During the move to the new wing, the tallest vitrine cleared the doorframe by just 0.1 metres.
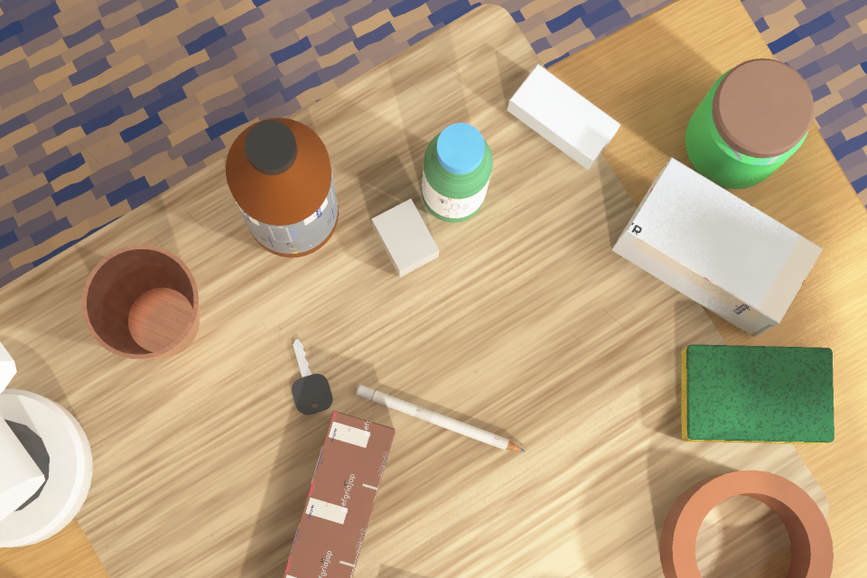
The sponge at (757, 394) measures 0.066 metres across.
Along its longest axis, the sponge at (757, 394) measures 0.103 metres.
